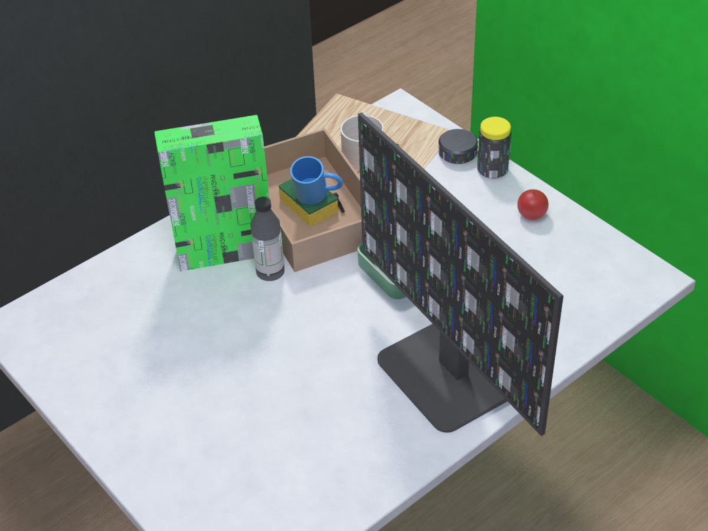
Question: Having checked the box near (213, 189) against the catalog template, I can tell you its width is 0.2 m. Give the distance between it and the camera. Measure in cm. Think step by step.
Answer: Physical size: about 20.0 cm, as given
Endpoints: (167, 201), (267, 183)
Size in the image = sqrt((267 - 167)^2 + (201 - 183)^2) = 102 px
Focal length: about 1200 px
Depth = focal length * physical size / size in the image = 1200 * 20.0 / 102 = 235.3 cm
